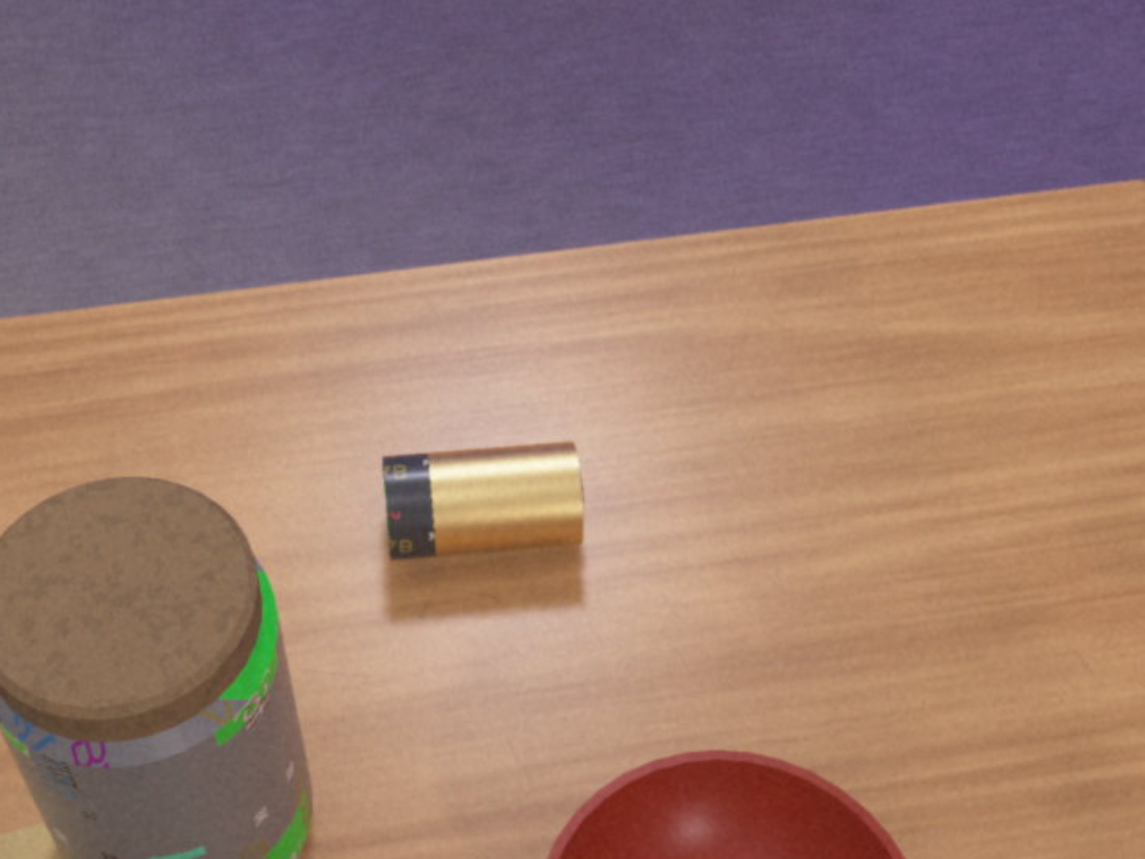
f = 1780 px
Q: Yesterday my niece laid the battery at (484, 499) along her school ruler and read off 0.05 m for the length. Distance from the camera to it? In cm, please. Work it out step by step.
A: Actual span ~ 5.0 cm (your figure)
Edge pixels: (385, 508), (582, 492)
Apparent span = sqrt((582 - 385)**2 + (508 - 492)**2) = 198 px
Depth = focal length * actual span / apparent span = 1780 * 5.0 / 198 = 44.9 cm
